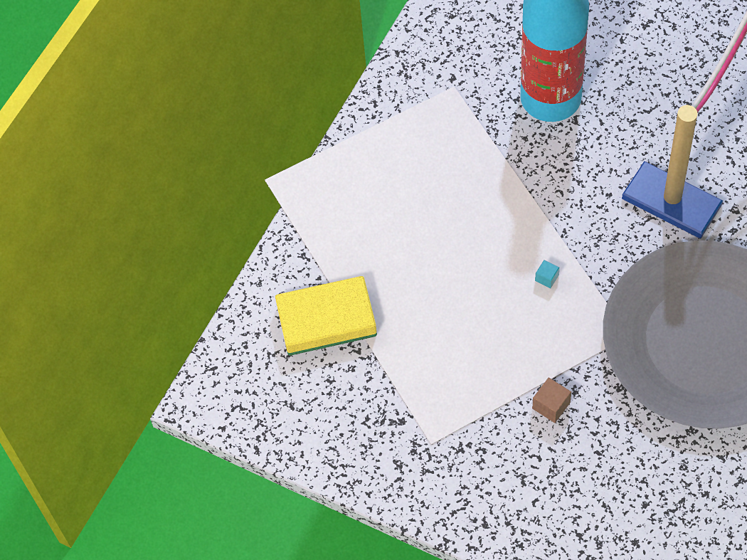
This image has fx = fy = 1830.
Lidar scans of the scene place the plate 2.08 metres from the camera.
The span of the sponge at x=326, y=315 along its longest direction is 0.1 metres.
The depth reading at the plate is 2.08 metres.
